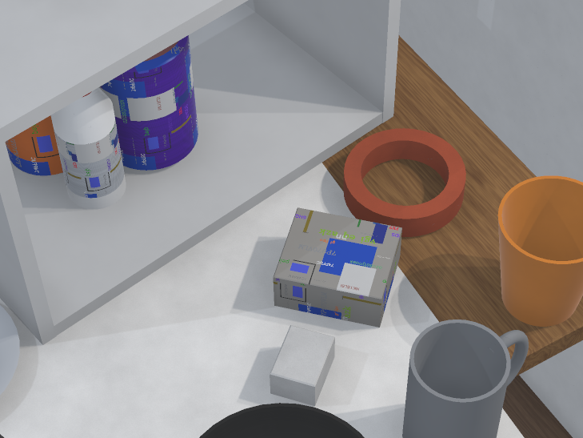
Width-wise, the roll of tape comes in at 10.3 centimeters.
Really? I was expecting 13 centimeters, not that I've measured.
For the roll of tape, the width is 10.3 centimeters.
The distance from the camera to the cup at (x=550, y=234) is 111.8 centimeters.
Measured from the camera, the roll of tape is 121.2 centimeters away.
